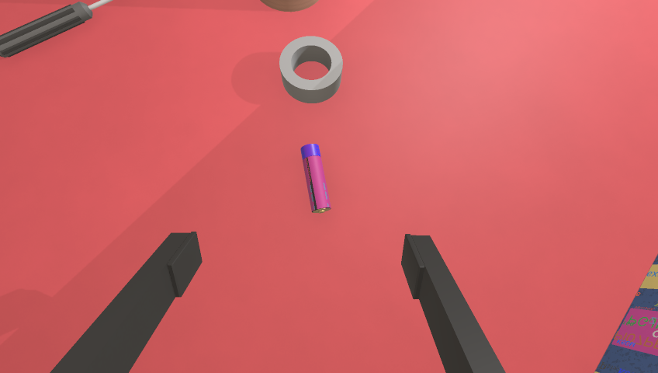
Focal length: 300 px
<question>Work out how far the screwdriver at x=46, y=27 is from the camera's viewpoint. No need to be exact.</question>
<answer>Around 24 centimeters.</answer>
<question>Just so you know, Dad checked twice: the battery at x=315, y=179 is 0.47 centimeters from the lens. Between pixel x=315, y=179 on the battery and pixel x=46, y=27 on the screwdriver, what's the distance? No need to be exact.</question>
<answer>Around 26 centimeters.</answer>
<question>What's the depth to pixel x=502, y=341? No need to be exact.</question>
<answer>Around 20 centimeters.</answer>
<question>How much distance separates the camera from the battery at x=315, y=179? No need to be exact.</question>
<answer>It looks closer to 21 centimeters, so I'd double-check that 0.47 centimeters.</answer>
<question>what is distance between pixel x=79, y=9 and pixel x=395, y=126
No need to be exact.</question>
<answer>Around 28 centimeters.</answer>
